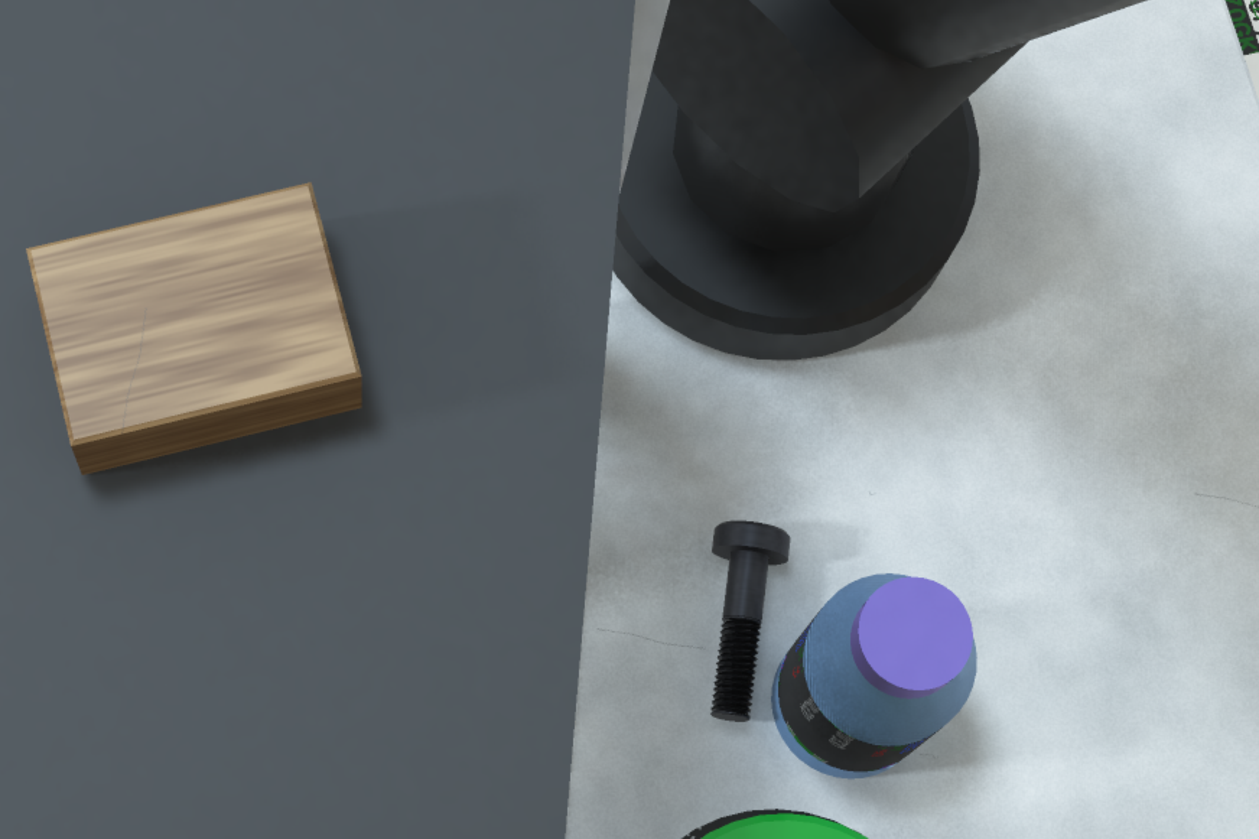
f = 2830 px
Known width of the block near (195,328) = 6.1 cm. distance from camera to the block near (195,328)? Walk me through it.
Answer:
Actual size ≈ 6.1 cm, as given
Opposite edges: (52, 362), (339, 294)
Apparent size = √((339 − 52)² + (362 − 294)²) = 295 px
Distance from the camera = focal length × actual size / apparent size = 2830 × 6.1 / 295 = 58.5 cm
